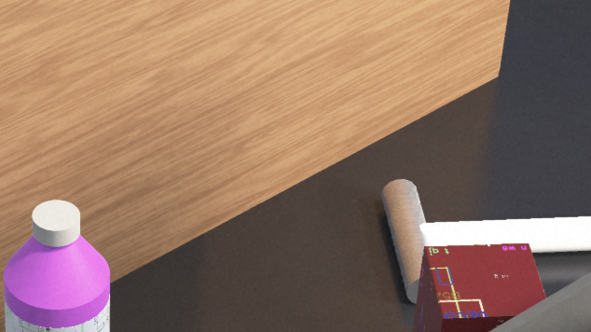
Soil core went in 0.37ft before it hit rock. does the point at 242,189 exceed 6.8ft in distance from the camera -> No
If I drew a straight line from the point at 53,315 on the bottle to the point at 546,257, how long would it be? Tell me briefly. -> Around 1.4ft, point to point.
